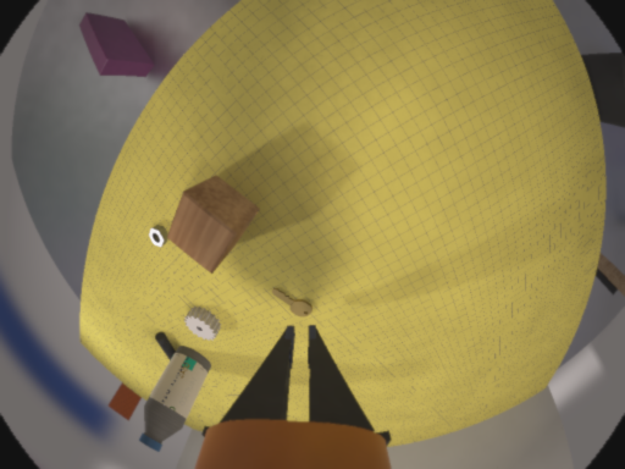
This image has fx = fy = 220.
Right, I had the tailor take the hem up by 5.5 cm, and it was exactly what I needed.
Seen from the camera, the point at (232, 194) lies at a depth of 13.3 cm.
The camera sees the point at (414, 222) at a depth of 13.4 cm.
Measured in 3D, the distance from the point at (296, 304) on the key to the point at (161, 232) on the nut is 13 cm.
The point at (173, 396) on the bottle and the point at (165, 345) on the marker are 8.2 cm apart.
